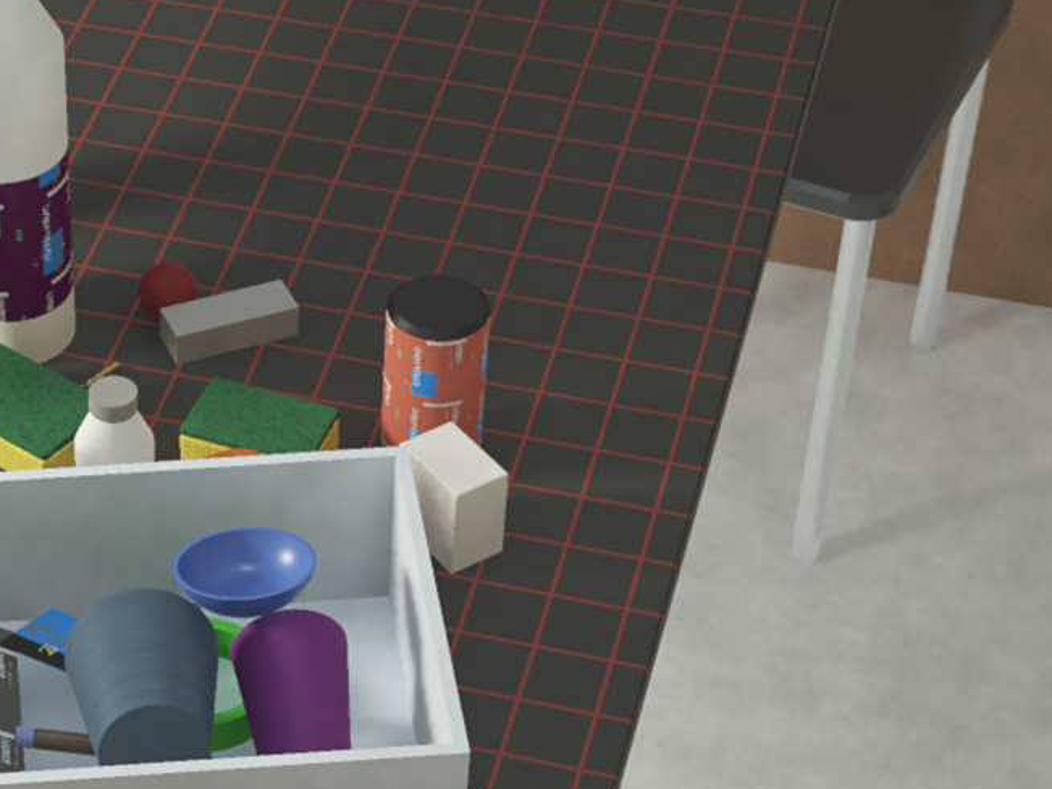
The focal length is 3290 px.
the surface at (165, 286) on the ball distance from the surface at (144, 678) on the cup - 0.48 meters
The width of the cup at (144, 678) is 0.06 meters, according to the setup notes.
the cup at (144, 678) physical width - 0.06 meters
